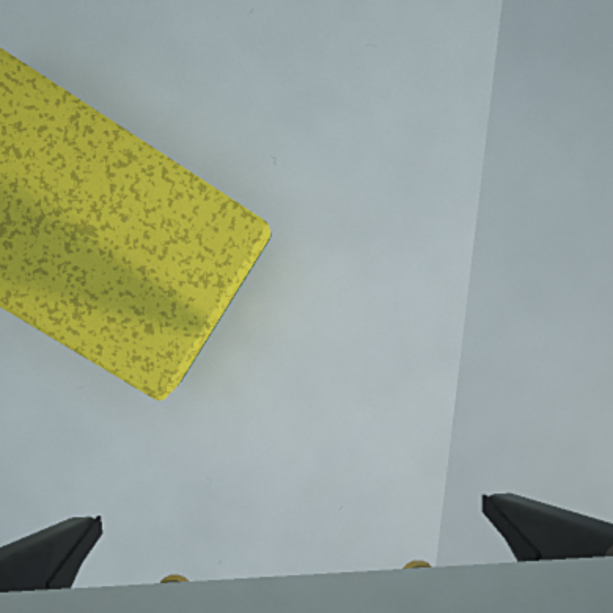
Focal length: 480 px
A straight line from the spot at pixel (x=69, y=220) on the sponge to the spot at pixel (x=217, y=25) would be 9 centimetres long.
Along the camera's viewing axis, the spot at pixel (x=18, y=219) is 15.9 centimetres out.
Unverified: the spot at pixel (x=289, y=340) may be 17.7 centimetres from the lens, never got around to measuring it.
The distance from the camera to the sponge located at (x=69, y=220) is 16 centimetres.
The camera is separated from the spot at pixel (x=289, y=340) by 19.1 centimetres.
